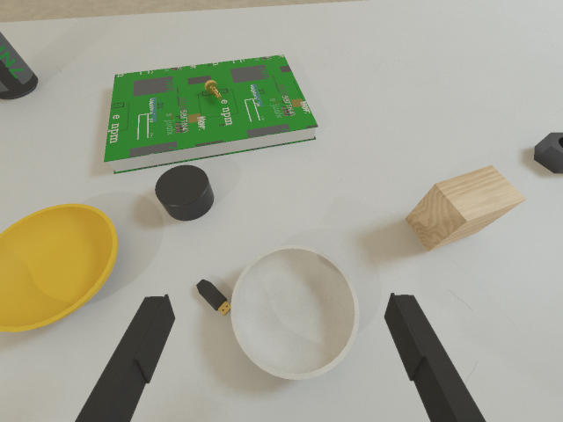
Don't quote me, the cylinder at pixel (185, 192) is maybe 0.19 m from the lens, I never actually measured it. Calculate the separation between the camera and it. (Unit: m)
The depth of the cylinder at pixel (185, 192) is 0.215 m.

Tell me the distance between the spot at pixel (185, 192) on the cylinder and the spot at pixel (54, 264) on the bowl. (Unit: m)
Between the spot at pixel (185, 192) on the cylinder and the spot at pixel (54, 264) on the bowl, the distance is 0.114 m.

